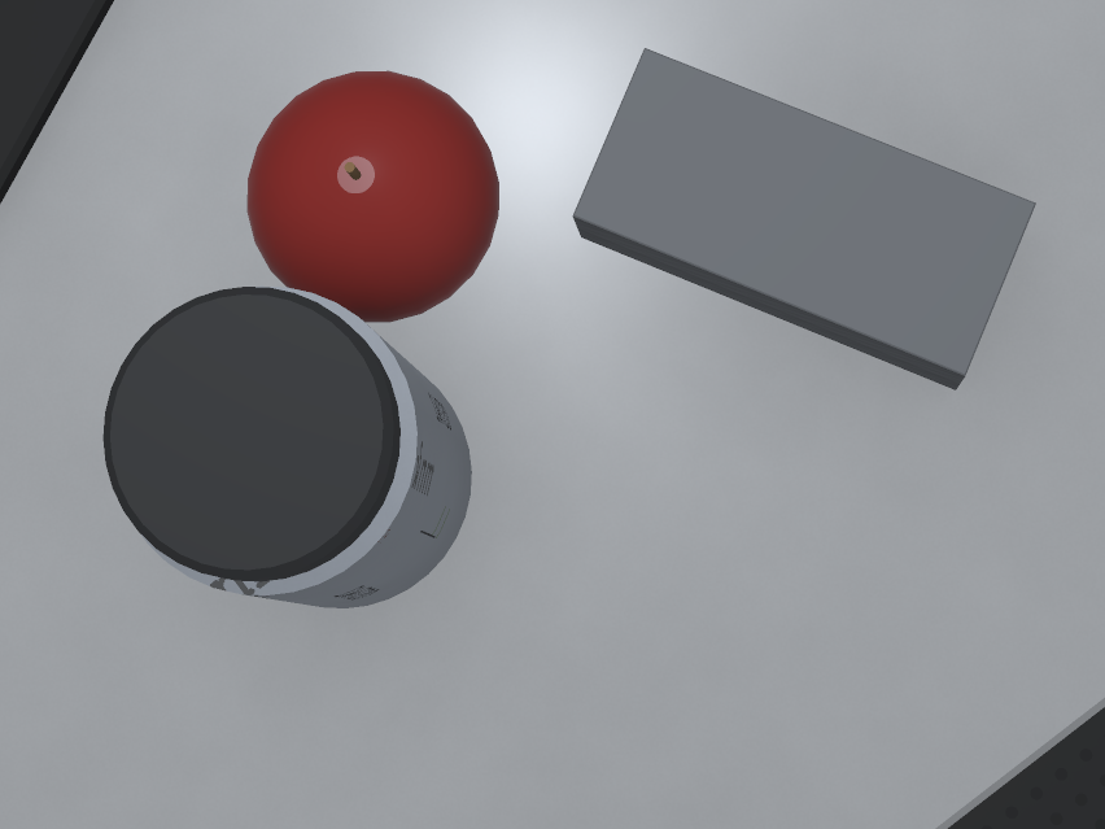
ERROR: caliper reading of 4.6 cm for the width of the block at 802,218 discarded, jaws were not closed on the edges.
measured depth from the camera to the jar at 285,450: 56.2 cm
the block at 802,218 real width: 5 cm
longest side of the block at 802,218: 10.5 cm
